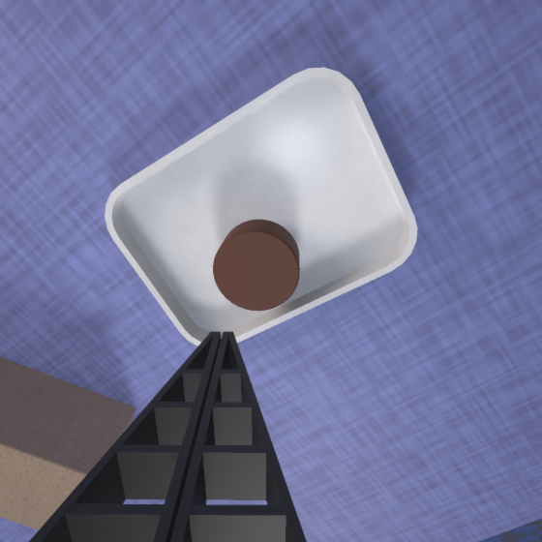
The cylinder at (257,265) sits 24.4 centimeters from the camera.
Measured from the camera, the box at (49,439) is 27.8 centimeters away.
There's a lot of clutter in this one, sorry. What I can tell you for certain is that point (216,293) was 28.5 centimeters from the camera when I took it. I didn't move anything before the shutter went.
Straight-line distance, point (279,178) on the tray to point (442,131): 10.4 centimeters.
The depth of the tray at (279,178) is 25.1 centimeters.
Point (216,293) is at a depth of 28.5 centimeters.
